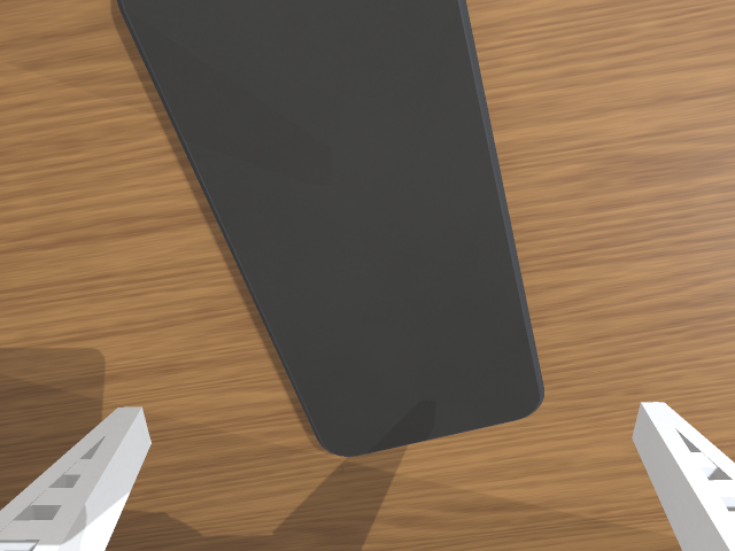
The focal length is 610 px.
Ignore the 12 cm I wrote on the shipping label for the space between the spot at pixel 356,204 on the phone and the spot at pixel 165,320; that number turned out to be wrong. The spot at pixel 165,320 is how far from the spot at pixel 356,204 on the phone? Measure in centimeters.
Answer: 7.3 cm
